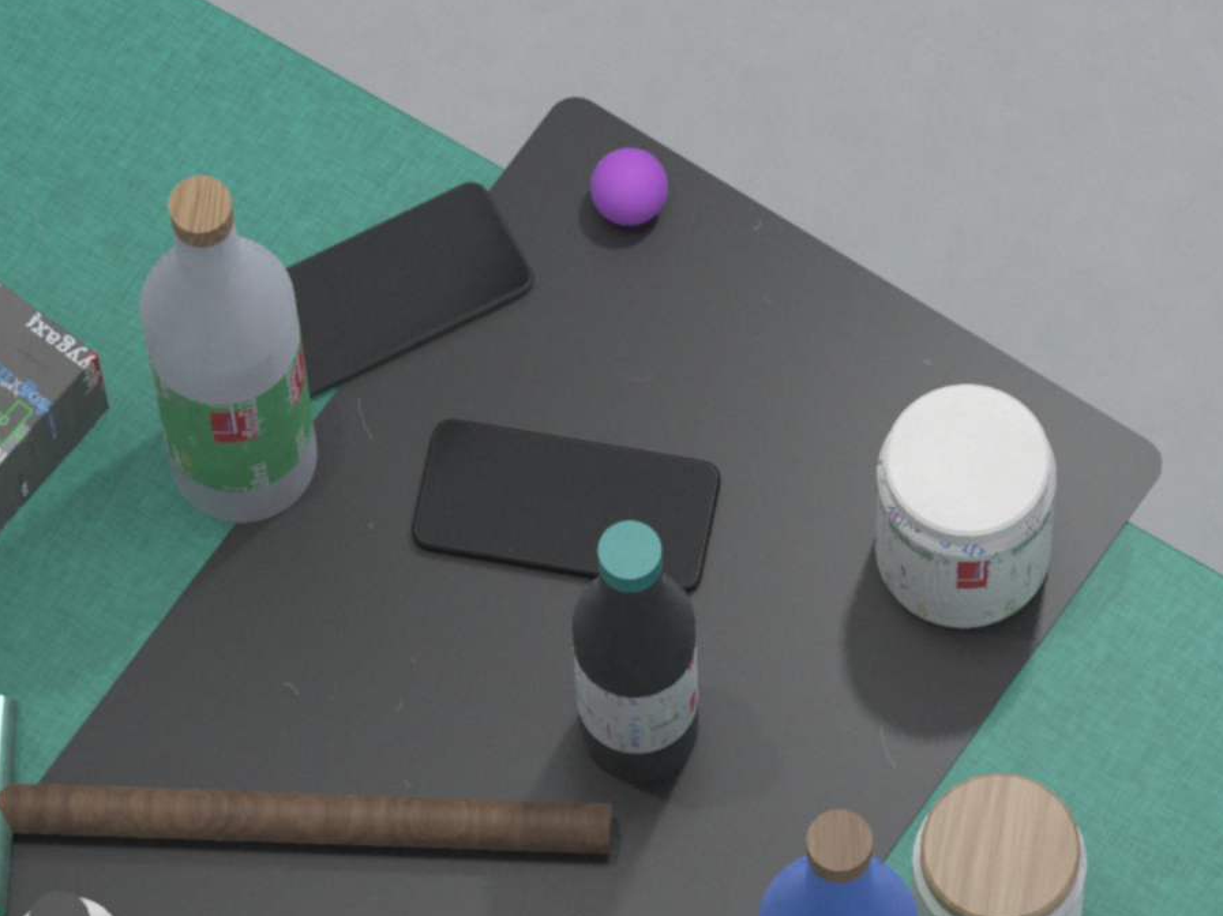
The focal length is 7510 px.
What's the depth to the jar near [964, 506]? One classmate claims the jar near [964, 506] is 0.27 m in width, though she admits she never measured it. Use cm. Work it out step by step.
Real size ≈ 8.6 cm
Opposite edges: (877, 503), (1053, 507)
Apparent size = √((1053 − 877)² + (507 − 503)²) = 176 px
Distance = focal length × real size ÷ apparent size = 7510 × 8.6 ÷ 176 = 367.0 cm
